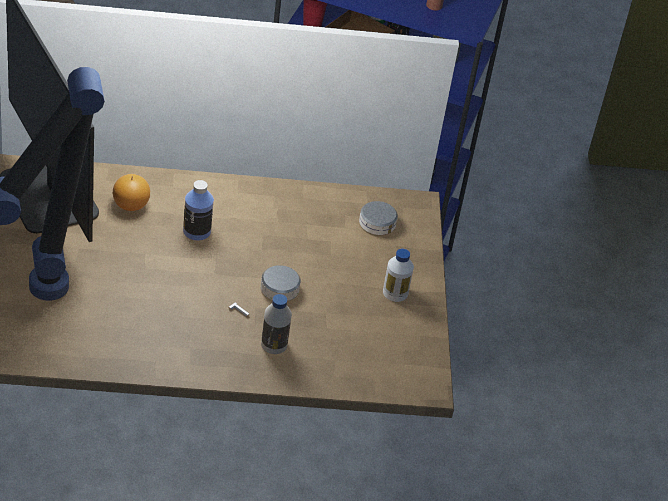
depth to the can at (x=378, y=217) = 3.7 m
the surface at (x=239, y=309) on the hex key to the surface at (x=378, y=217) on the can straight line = 0.4 m
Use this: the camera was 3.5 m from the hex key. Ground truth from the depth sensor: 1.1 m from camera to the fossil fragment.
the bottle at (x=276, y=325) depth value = 3.4 m
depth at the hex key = 3.5 m
